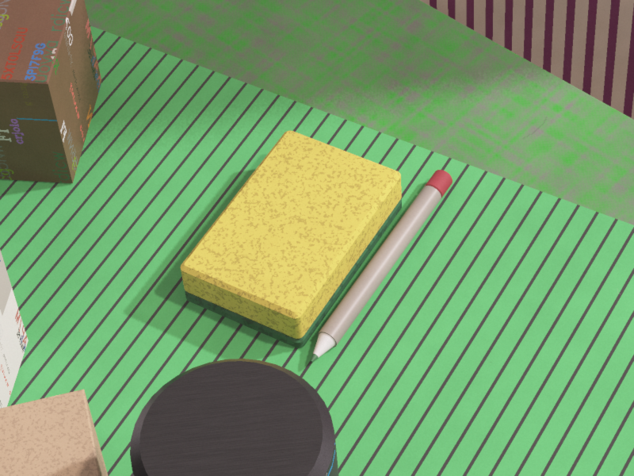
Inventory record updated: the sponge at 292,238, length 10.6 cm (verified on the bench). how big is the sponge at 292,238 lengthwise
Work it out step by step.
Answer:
Physical span = 10.6 cm (given)
So the length is 10.6 cm.
